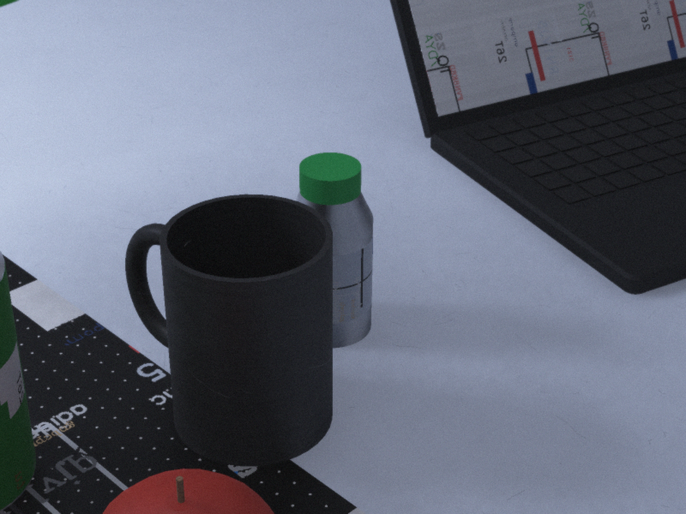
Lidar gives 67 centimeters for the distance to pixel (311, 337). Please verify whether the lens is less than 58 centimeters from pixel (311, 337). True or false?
False.
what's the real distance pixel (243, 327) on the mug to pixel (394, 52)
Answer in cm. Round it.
About 61 centimeters.
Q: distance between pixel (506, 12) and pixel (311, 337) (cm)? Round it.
About 49 centimeters.
